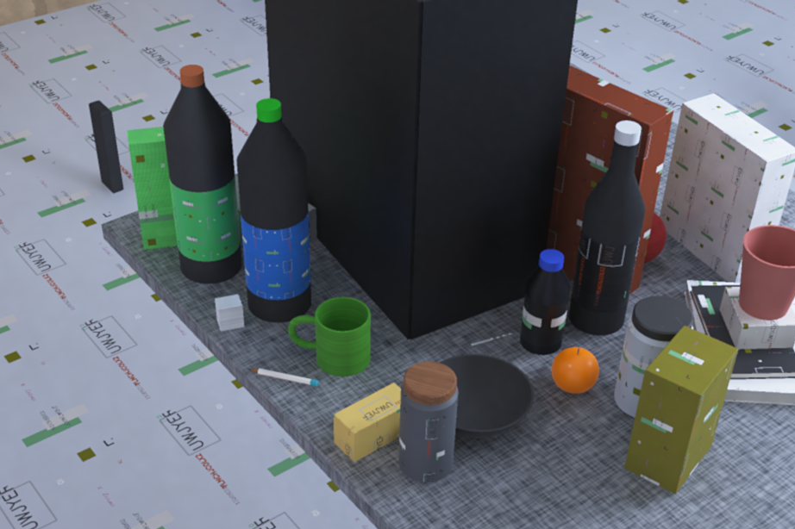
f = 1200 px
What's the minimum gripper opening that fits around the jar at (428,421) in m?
approx. 0.06m
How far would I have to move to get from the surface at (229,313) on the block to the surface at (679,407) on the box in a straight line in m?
approx. 0.61m
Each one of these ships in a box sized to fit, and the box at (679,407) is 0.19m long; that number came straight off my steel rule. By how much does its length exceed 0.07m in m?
0.12m
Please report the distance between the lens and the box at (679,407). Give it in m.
approx. 1.35m
